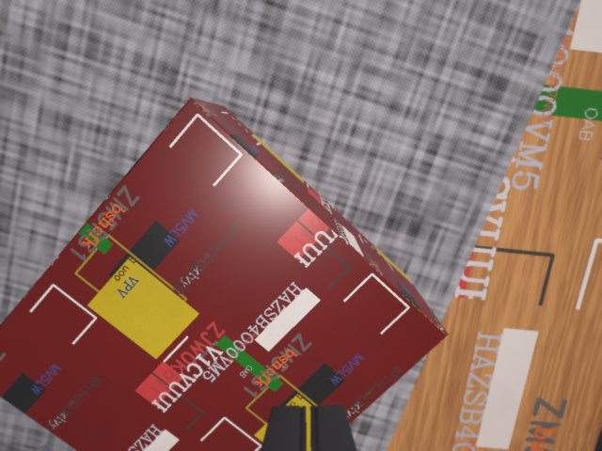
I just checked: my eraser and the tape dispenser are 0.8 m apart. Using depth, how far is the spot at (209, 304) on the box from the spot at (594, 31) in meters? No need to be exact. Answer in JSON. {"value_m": 0.25}
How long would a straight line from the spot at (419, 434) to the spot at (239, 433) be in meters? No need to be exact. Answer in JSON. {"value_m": 0.15}
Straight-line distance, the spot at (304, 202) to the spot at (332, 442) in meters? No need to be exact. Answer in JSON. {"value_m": 0.1}
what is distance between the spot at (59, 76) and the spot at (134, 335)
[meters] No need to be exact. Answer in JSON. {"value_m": 0.15}
